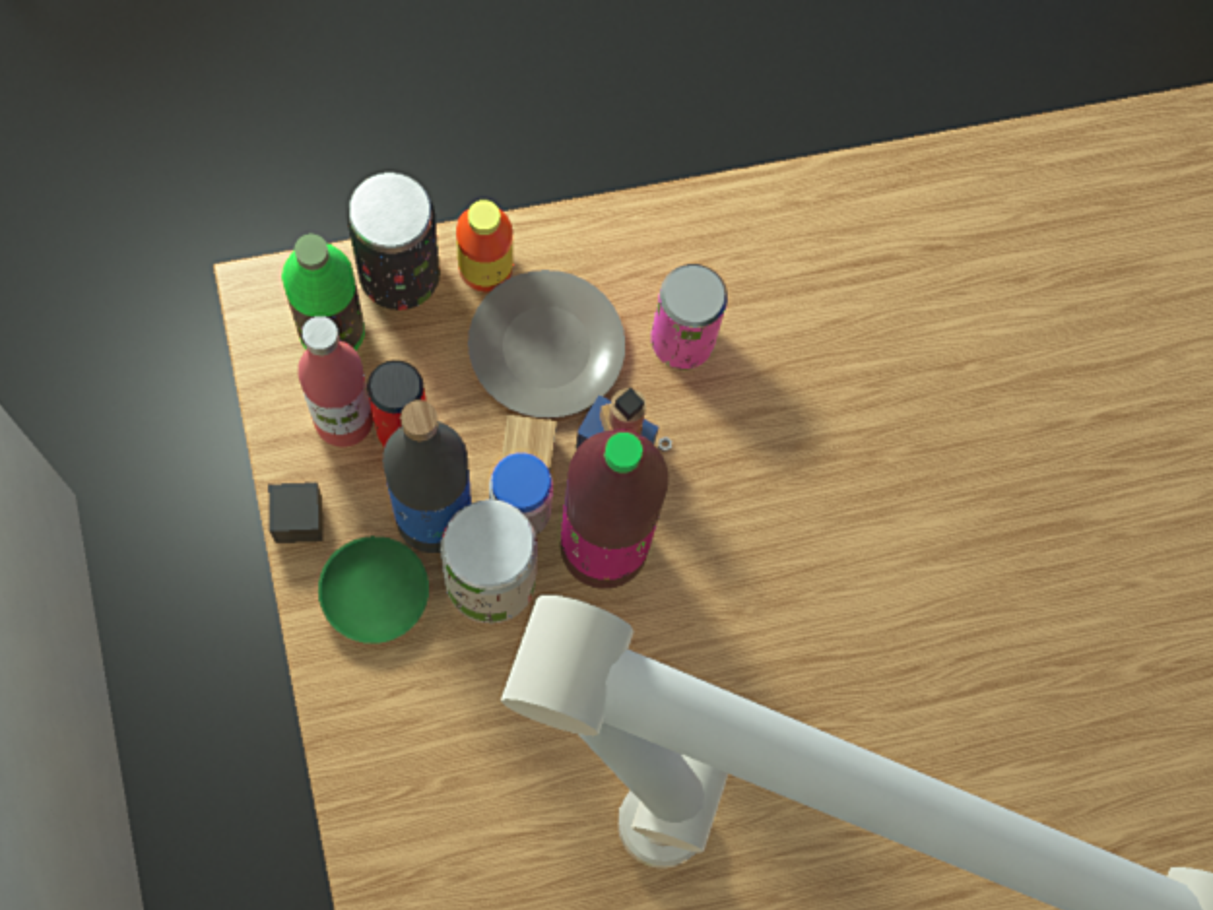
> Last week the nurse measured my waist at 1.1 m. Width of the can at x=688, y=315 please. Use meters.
0.06 m
